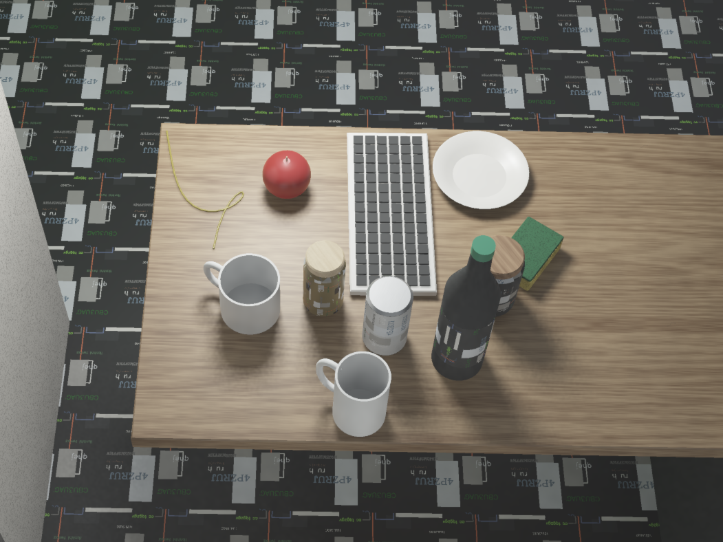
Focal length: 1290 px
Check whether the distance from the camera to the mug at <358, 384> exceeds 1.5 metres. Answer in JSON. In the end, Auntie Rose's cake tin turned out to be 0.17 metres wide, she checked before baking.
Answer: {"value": true}
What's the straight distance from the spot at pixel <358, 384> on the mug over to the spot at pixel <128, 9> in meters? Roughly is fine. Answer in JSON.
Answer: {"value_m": 1.6}
